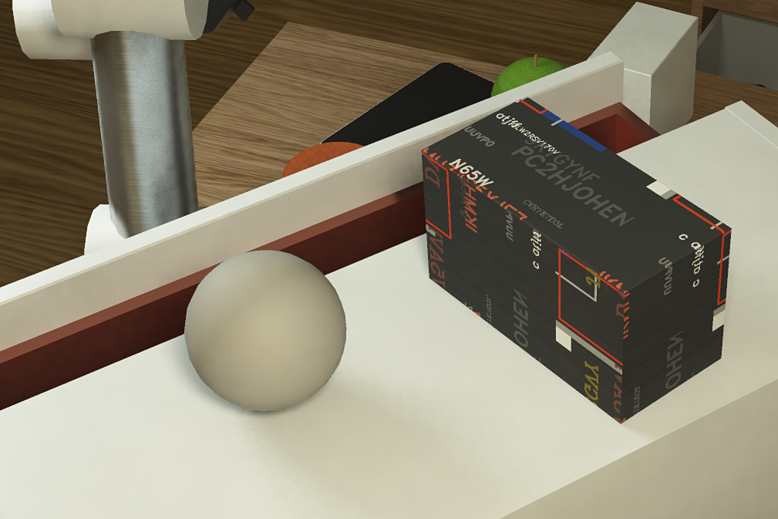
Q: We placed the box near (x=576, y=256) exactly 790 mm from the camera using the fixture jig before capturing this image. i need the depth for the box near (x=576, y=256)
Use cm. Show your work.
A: Depth ~ 79.0 cm (as stated)
No estimate is needed, so the answer is 79.0 cm.
